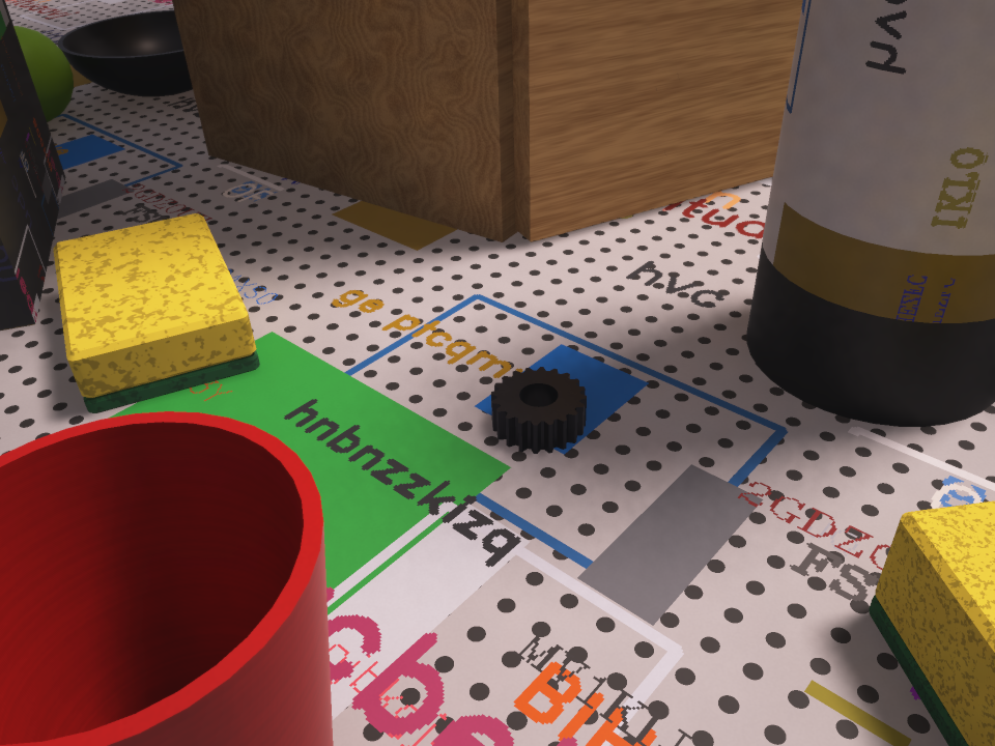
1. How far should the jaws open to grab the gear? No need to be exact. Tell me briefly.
3 cm or so.
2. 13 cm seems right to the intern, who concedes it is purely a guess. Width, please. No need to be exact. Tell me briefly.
Maybe 3 cm.
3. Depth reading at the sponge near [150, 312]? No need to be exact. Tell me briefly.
Maybe 30 cm.
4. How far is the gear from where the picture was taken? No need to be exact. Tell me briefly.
Estimated at 27 cm.
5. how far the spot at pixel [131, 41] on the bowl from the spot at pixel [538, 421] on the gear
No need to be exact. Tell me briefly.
Approximately 50 cm.
